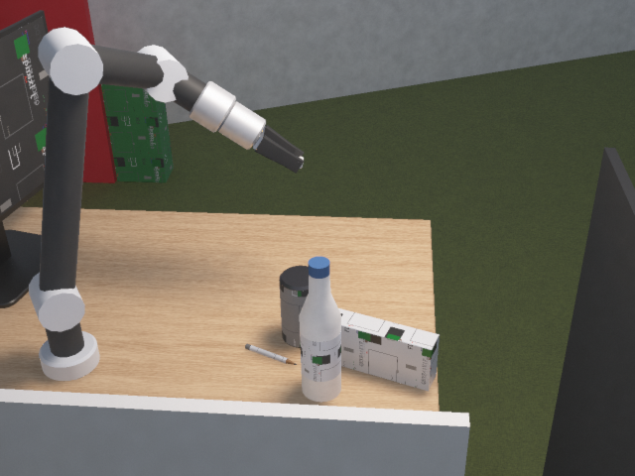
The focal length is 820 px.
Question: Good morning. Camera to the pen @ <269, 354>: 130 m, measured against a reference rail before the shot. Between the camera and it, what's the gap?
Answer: 130 m can't be right. It looks like about 130.5 centimetres.

